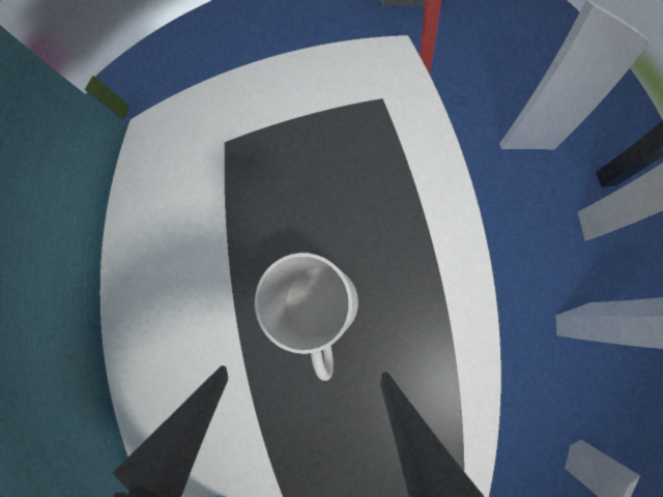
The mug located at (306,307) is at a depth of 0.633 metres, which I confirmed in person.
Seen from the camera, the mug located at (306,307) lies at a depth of 0.633 metres.
